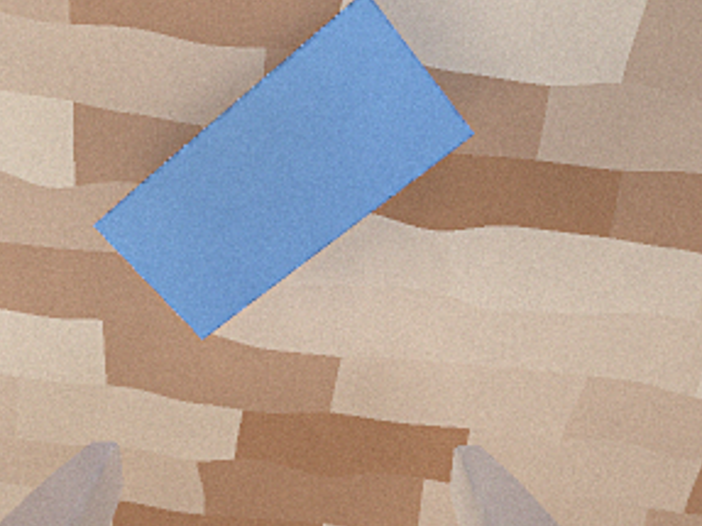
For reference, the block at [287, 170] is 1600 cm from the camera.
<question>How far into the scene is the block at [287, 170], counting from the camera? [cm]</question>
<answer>About 14.2 cm, going by the photo. Is 1600 cm a typo?</answer>
